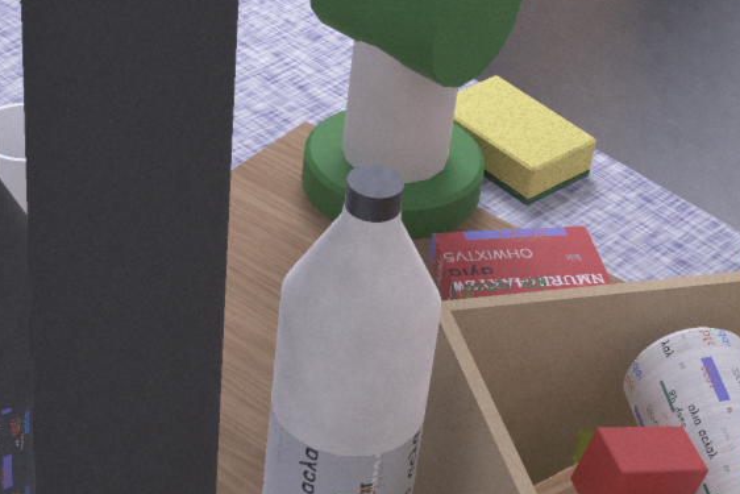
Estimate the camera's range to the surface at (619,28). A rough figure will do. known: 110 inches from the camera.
110 inches
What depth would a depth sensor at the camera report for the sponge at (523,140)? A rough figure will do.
56 inches
